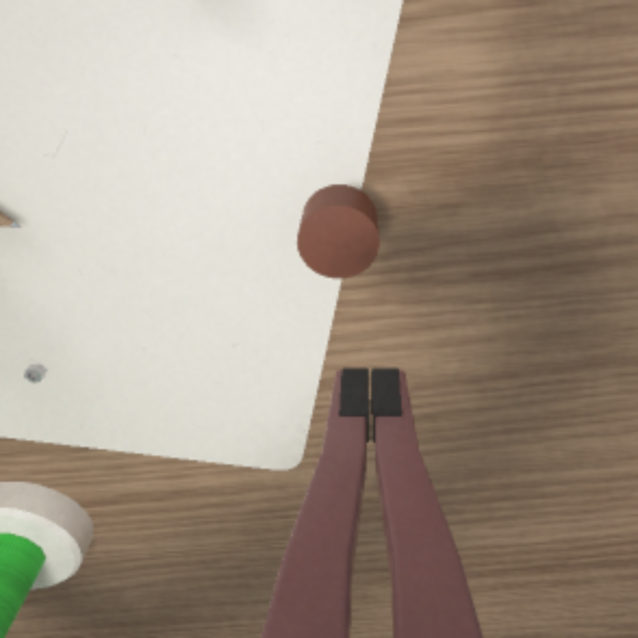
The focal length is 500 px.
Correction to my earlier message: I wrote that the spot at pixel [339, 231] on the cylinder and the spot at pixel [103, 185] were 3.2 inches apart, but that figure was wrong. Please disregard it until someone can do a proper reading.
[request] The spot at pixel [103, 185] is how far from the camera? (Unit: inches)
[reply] 9.6 inches
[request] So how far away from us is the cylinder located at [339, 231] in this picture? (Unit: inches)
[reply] 8.7 inches
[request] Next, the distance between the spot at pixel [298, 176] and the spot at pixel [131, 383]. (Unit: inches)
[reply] 6.7 inches
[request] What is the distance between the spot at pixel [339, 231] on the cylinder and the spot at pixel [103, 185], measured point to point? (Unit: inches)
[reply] 4.7 inches
